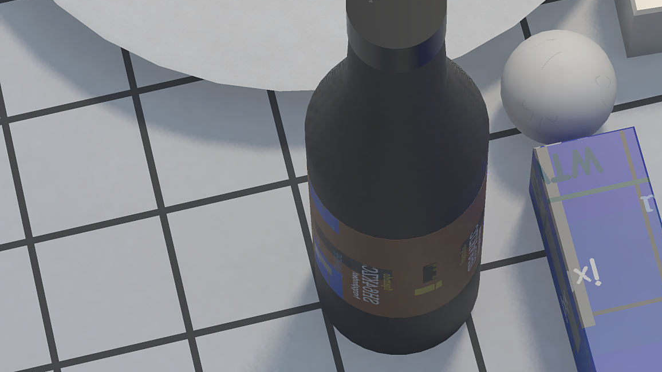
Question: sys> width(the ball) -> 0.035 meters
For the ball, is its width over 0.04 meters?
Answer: no

